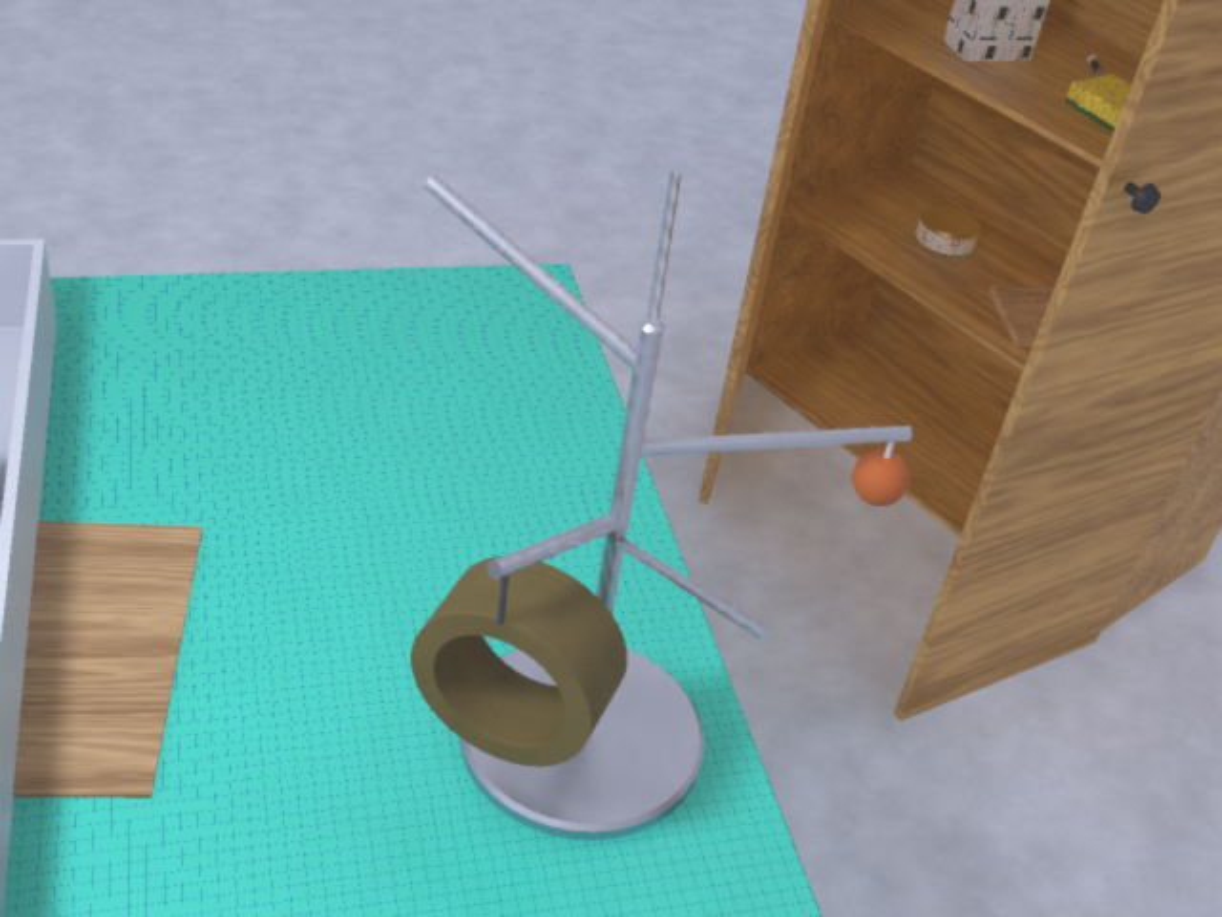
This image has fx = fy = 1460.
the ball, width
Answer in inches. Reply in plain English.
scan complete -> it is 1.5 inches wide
For the ball, the width is 1.5 inches.
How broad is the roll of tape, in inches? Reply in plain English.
The physical width of the roll of tape comes out to 4.9 inches.
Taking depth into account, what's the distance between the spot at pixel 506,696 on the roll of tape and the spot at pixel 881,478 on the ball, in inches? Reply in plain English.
The distance from the spot at pixel 506,696 on the roll of tape to the spot at pixel 881,478 on the ball is 11.7 inches.
